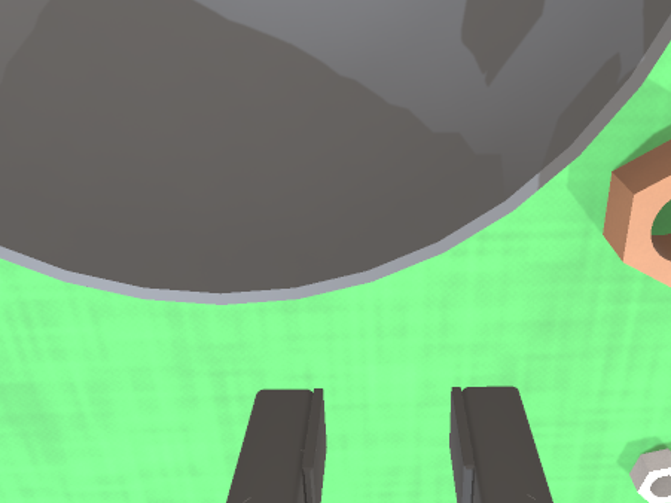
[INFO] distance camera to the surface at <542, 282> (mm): 234
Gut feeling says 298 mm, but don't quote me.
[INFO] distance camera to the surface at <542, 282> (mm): 234
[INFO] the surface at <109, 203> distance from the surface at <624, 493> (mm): 234
